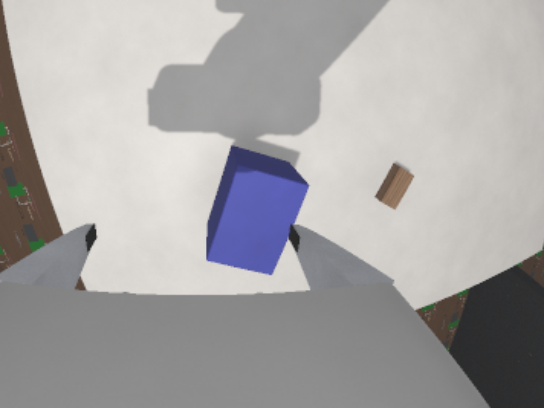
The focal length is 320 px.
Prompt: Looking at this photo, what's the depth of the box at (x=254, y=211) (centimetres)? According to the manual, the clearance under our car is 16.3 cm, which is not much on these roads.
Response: roughly 25.7 cm

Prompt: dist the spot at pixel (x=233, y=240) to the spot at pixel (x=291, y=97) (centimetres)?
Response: roughly 14.5 cm

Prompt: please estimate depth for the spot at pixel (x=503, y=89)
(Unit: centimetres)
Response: roughly 34.4 cm

